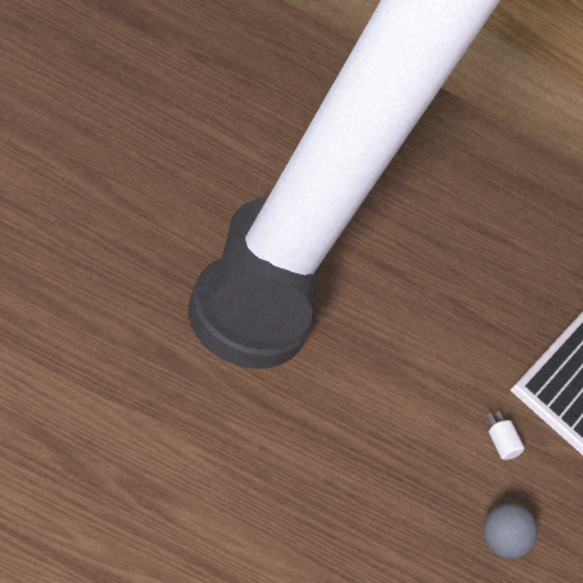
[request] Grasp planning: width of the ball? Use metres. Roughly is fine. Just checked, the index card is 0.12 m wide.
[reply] 0.05
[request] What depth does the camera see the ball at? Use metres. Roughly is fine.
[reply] 0.96
